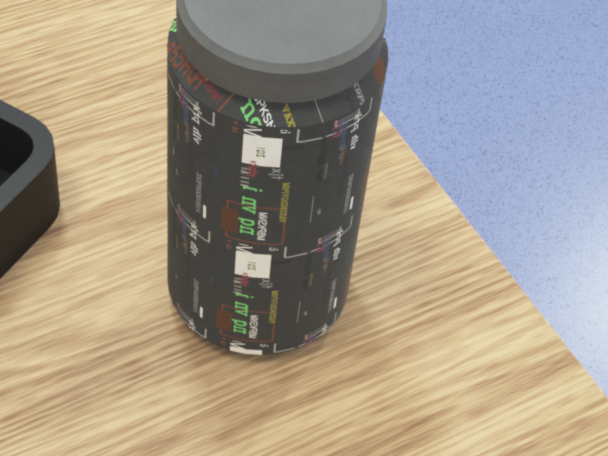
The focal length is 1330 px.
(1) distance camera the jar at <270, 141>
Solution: Approximately 375 millimeters.
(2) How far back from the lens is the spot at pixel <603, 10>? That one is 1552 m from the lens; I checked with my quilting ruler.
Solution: That 1552 m doesn't fit this picture. I'd estimate 1552 millimeters.
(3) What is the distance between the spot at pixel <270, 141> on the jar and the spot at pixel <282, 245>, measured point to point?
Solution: Approximately 48 millimeters.
